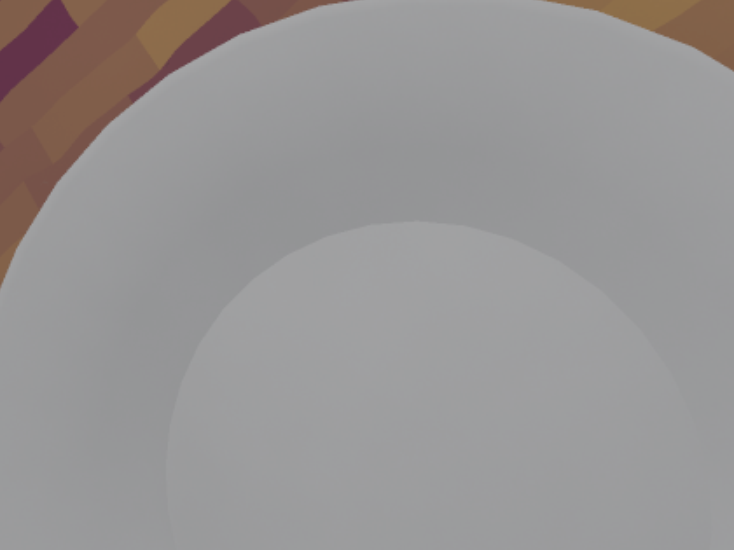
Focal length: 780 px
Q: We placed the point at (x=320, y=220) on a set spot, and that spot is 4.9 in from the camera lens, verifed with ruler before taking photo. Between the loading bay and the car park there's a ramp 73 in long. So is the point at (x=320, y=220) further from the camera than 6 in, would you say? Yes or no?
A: No
